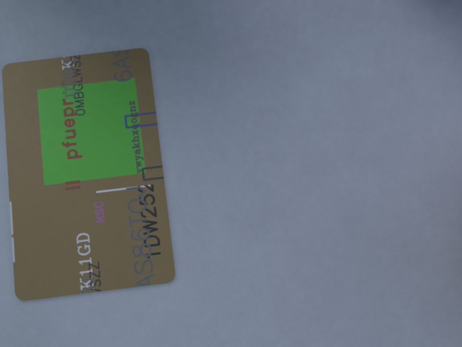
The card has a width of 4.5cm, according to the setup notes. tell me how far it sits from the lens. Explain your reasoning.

True size ≈ 4.5 cm (given)
Opposite edges: (8, 183), (162, 164)
Size in the image = sqrt((162 - 8)^2 + (183 - 164)^2) = 155 px
Focal length ≈ 670 px
Depth = focal length * true size / size in the image = 670 * 4.5 / 155 = 19.5 cm
